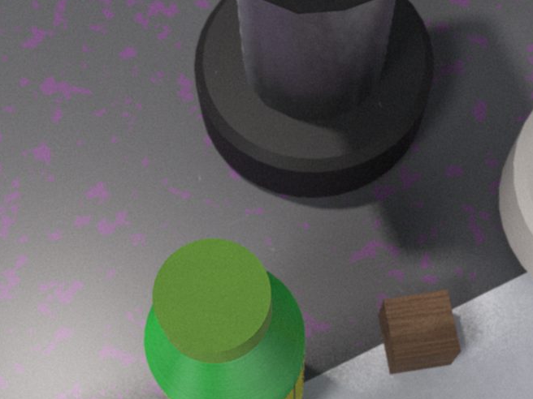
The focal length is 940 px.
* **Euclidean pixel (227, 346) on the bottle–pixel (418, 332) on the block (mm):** 143
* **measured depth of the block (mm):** 356
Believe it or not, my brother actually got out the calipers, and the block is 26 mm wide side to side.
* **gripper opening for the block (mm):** 26
